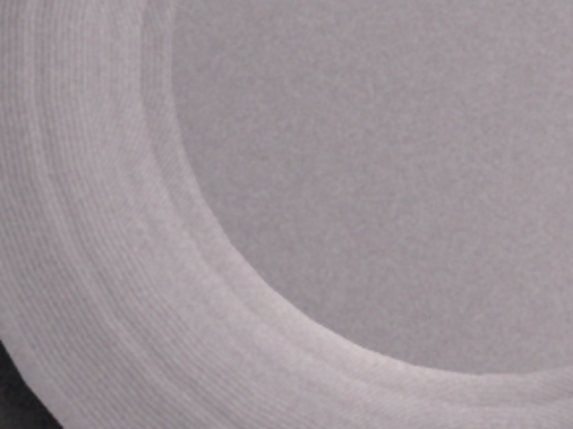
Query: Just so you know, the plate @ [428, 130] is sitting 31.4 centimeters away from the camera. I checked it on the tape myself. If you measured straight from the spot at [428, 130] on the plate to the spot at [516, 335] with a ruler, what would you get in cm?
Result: 3.9
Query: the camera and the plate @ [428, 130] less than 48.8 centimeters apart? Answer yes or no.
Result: yes
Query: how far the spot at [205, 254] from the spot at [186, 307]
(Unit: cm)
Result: 1.1
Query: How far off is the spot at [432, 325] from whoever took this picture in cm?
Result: 30.9
